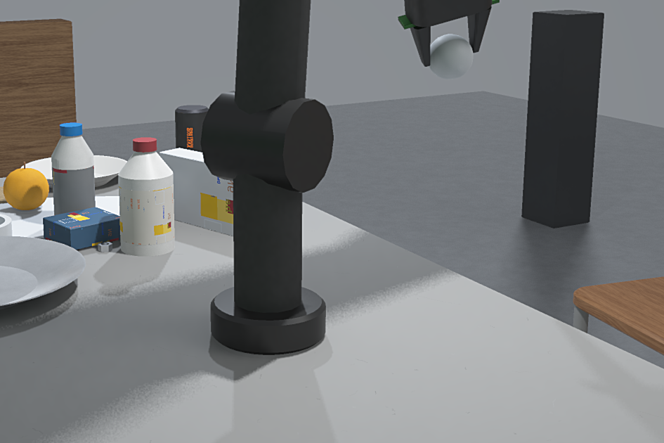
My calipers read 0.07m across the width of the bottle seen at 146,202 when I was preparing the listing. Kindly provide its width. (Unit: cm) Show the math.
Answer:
Physical size: about 7.0 cm (your figure)
Answer: 7.0 cm
